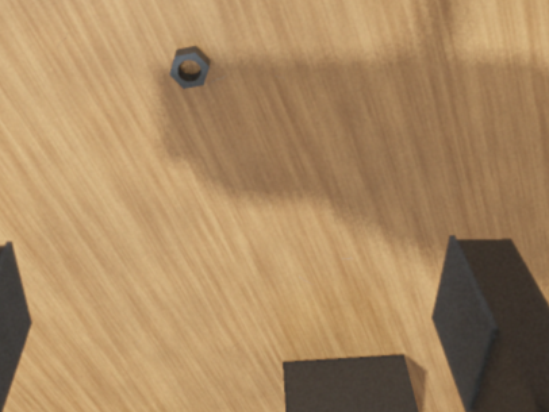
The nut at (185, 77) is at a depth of 24 centimetres.
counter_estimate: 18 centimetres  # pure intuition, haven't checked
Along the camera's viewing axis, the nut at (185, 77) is 24 centimetres out.
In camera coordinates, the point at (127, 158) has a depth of 26 centimetres.
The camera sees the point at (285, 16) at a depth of 23 centimetres.
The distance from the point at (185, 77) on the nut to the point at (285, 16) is 4 centimetres.
